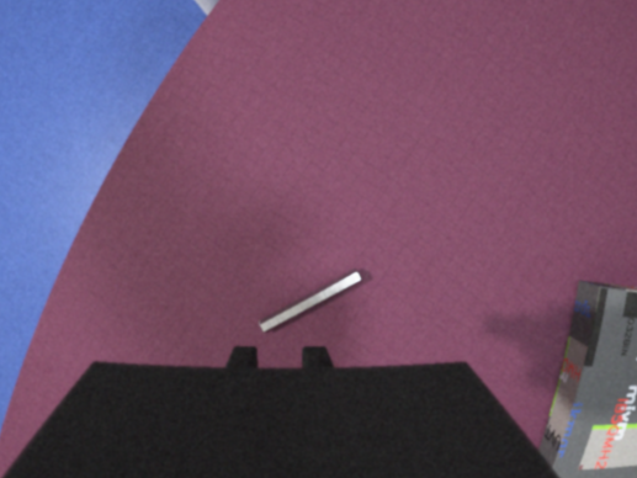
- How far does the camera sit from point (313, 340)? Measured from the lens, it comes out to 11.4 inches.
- 11.4 inches.
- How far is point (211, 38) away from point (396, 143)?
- ~6.2 inches.
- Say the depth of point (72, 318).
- ~12.1 inches.
